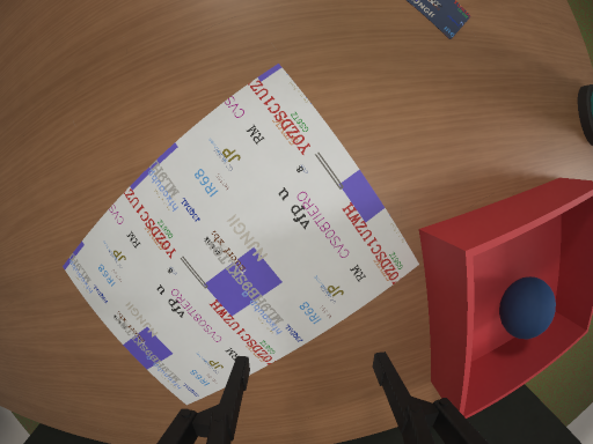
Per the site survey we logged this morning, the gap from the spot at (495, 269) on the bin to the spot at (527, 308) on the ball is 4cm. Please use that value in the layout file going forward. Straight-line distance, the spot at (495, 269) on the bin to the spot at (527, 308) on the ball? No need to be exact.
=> 4cm.
